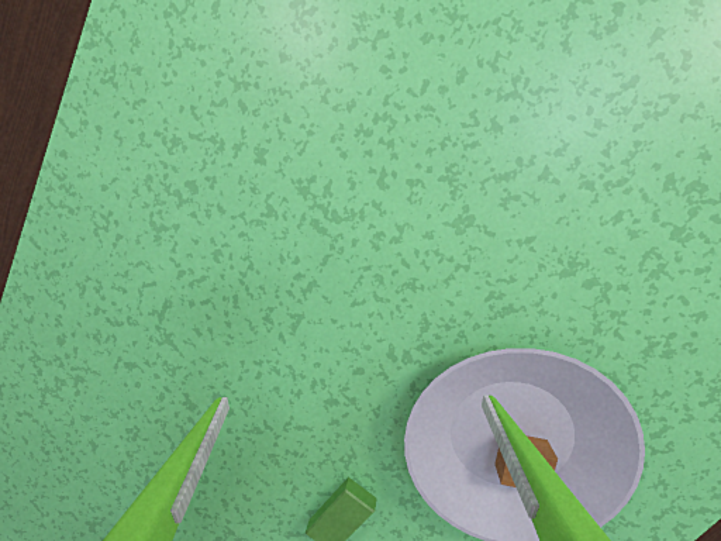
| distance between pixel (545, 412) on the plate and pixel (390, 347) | 11.7 cm |
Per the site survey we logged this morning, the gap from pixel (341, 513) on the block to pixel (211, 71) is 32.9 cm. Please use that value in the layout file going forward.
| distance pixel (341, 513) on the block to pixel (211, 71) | 32.9 cm |
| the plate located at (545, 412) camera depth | 23.3 cm |
